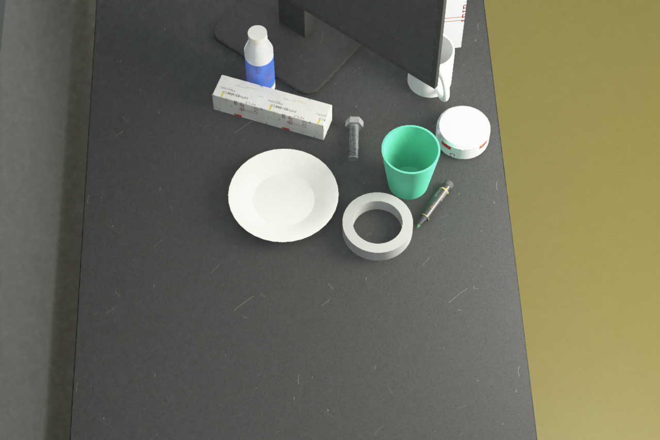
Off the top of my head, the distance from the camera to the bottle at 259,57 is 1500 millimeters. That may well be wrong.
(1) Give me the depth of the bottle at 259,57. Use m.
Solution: 2.22
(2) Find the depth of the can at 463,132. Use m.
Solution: 2.22
